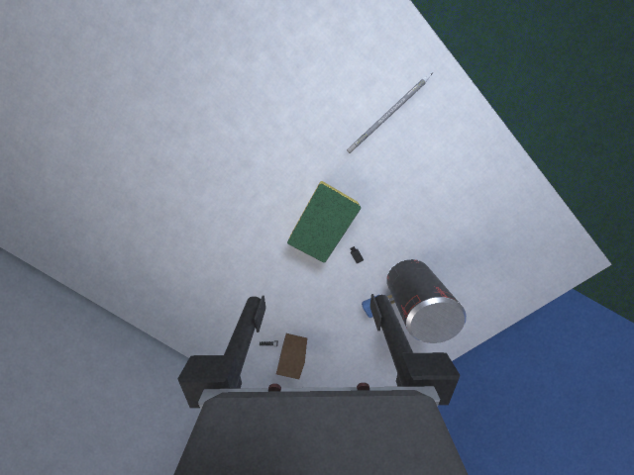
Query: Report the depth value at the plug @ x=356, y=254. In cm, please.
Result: approximately 36.1 cm
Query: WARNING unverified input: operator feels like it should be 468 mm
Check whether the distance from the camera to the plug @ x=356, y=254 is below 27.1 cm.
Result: nope
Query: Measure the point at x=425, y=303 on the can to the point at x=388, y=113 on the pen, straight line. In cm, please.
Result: approximately 24.6 cm
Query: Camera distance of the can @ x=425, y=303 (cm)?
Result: approximately 26.9 cm
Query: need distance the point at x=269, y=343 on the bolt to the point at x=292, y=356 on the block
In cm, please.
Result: approximately 6.8 cm
